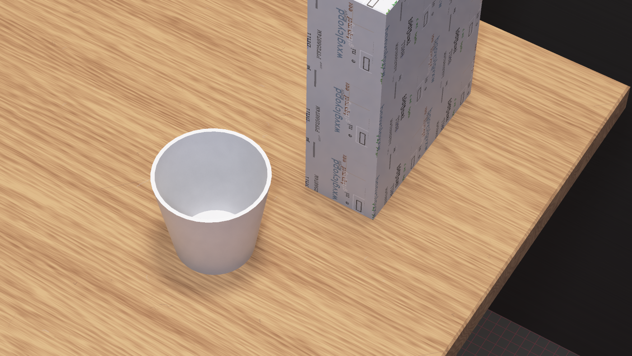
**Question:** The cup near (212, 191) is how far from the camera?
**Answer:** 1.27 m

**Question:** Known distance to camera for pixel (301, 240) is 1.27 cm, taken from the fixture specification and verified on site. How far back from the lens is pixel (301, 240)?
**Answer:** It looks closer to 1.27 m, so I'd double-check that 1.27 cm.

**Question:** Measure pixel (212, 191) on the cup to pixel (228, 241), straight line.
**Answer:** 0.07 m

